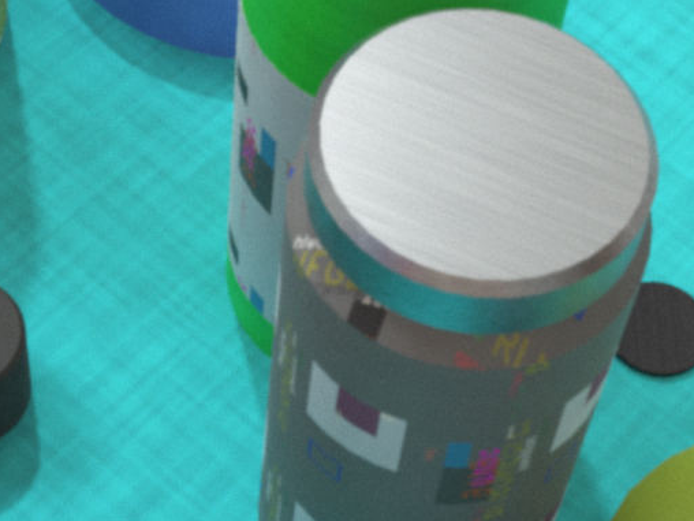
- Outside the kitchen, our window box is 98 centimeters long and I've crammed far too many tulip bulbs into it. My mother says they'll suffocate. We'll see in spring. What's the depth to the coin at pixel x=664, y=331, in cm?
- 49cm.
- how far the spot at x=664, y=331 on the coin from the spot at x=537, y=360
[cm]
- 15.7cm.
